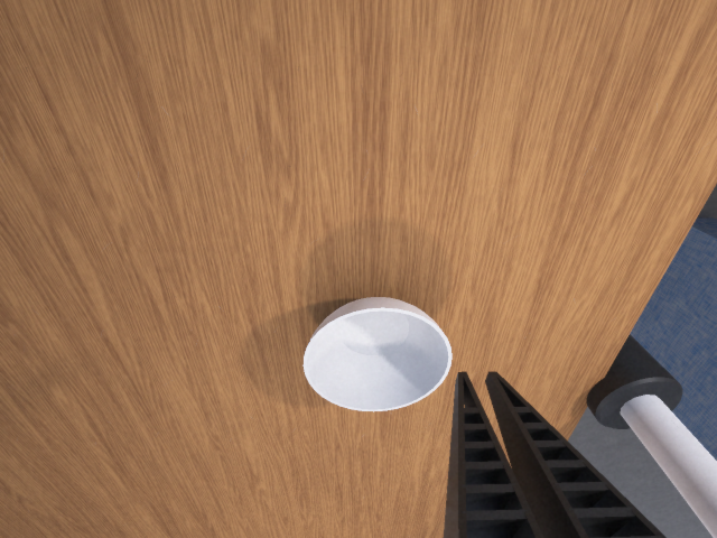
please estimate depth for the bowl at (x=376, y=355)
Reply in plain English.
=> 33.5 centimeters from the camera.
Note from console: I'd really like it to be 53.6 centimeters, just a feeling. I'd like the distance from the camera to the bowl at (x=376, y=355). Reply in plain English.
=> Its depth is about 33.5 centimeters.
